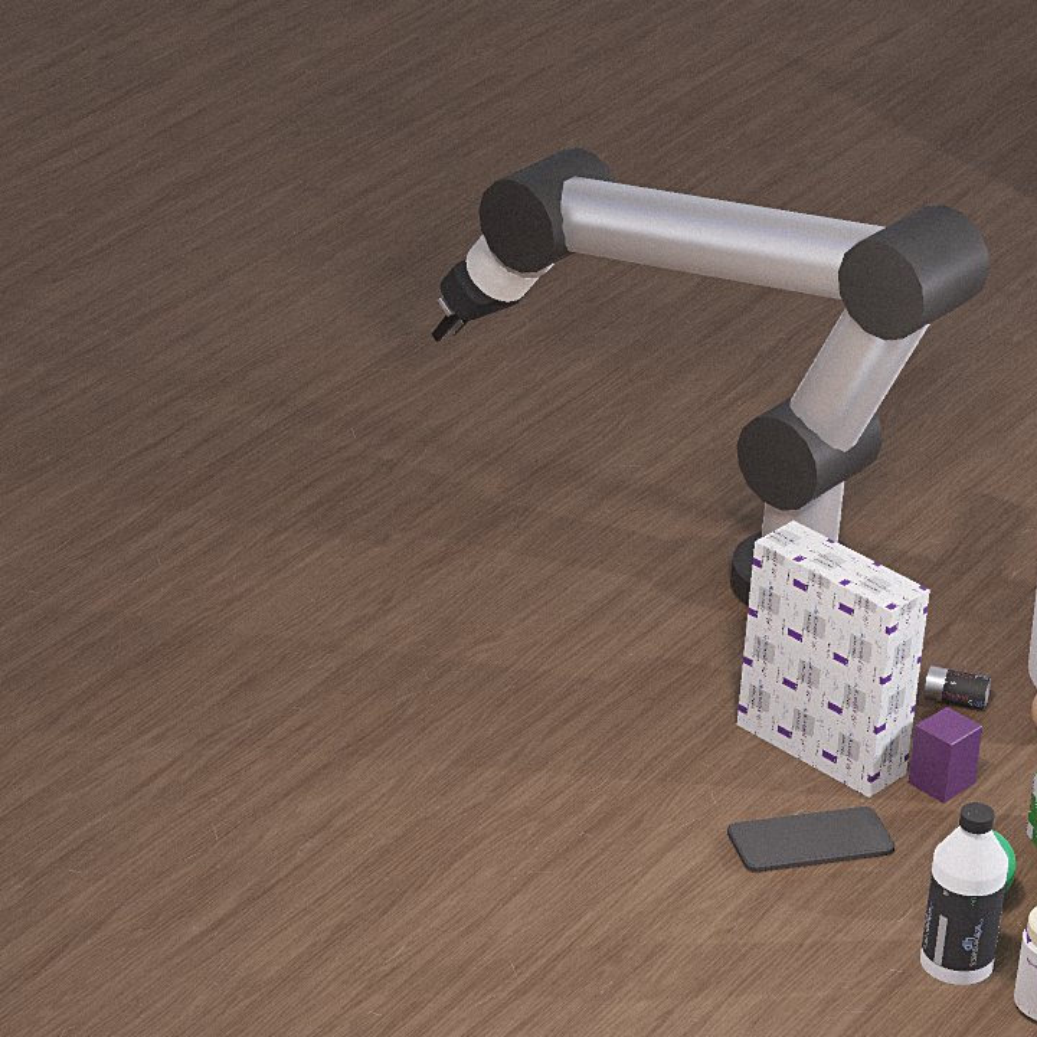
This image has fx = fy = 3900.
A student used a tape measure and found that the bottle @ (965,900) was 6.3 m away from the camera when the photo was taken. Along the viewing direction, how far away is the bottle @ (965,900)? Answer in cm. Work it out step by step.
Depth = 630.0 cm (your figure)
So the depth is 630.0 cm.
